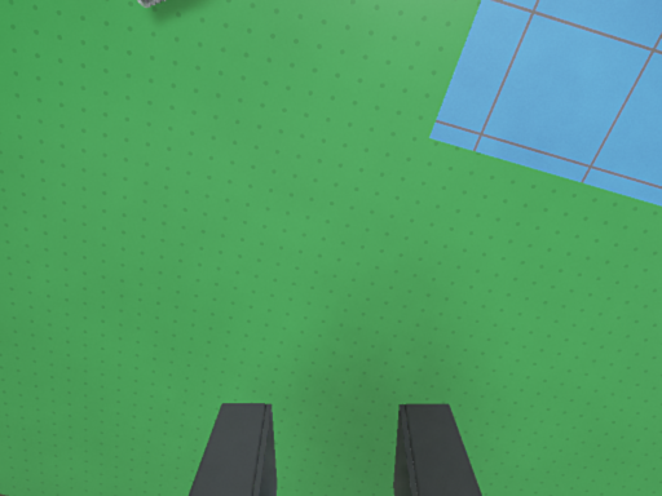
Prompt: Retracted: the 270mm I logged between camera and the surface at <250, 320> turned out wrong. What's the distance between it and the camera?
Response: Roughly 341mm.

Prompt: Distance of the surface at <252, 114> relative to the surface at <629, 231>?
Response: Roughly 204mm.

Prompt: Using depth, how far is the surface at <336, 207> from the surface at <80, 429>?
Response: Roughly 248mm.

